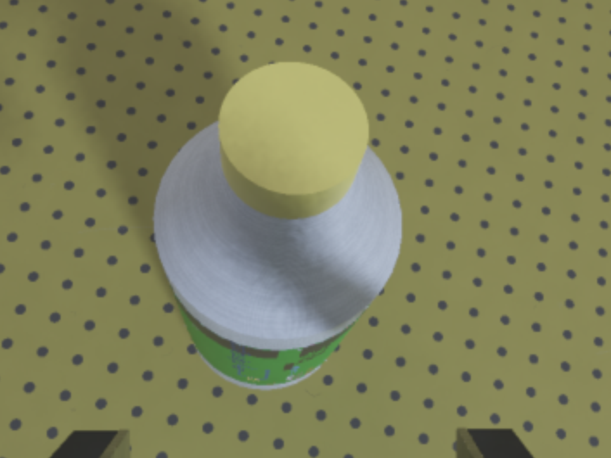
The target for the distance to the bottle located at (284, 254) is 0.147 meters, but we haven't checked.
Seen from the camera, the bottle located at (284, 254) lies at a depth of 0.145 meters.
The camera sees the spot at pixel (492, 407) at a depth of 0.271 meters.
